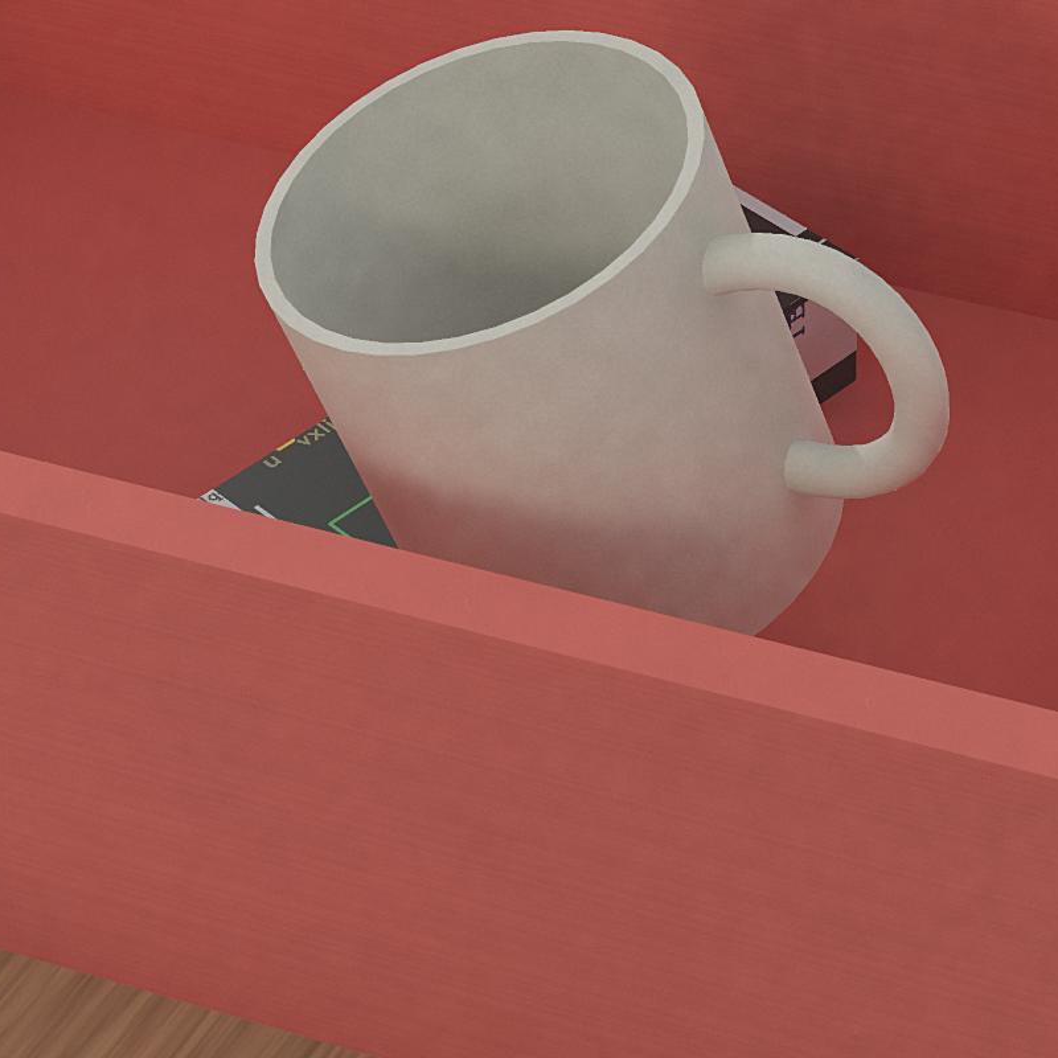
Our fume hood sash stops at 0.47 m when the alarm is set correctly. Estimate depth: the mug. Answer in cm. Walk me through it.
Actual size ≈ 12.4 cm
Endpoints: (345, 110), (807, 583)
Size in pixels = √((807 - 345)² + (583 - 110)²) = 661 px
Focal length ≈ 3630 px
Distance = focal length · actual size / size in pixels = 3630 · 12.4 / 661 = 68.1 cm
